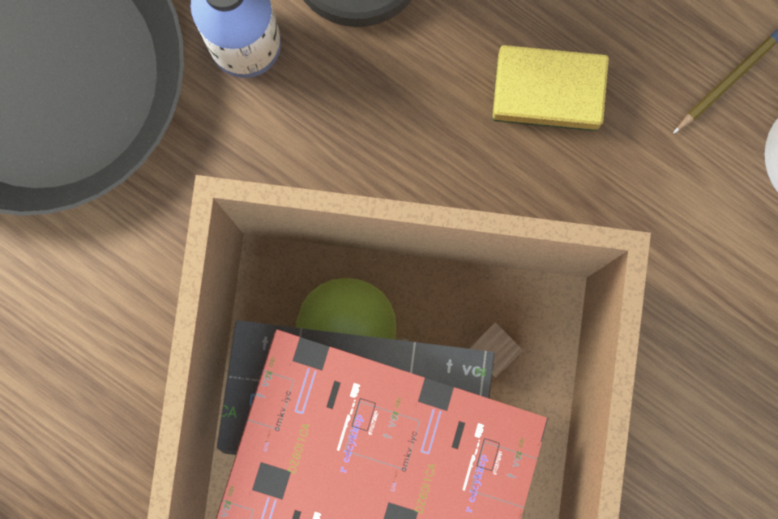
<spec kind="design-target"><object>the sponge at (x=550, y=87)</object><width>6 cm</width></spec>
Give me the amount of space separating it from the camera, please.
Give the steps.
Actual size ≈ 5.9 cm
Edge pixels: (546, 126), (554, 50)
Apparent size = √((554 − 546)² + (126 − 50)²) = 76 px
Focal length ≈ 1570 px
Distance = focal length × actual size ÷ apparent size = 1570 × 5.9 ÷ 76 = 121.9 cm
